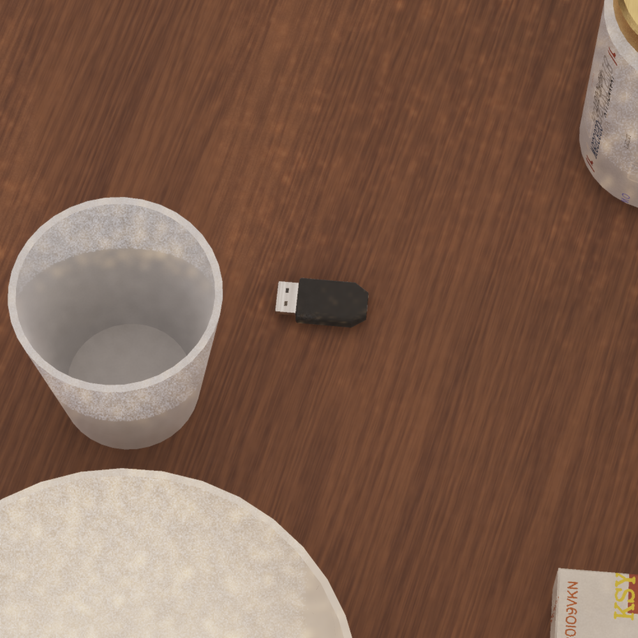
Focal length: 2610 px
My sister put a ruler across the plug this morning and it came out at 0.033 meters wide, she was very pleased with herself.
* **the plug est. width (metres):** 0.033
